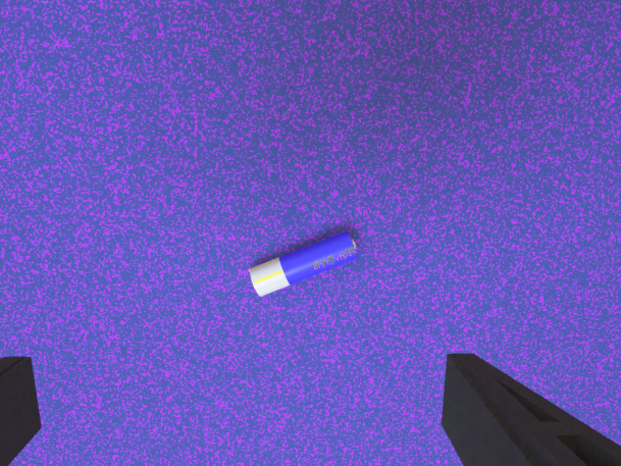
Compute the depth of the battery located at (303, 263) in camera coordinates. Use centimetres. Looks like 19.9 centimetres.
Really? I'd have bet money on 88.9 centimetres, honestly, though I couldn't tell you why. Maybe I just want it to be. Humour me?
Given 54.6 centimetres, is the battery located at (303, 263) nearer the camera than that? Yep.
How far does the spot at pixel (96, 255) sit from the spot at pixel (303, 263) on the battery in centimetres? Looks like 10.1 centimetres.
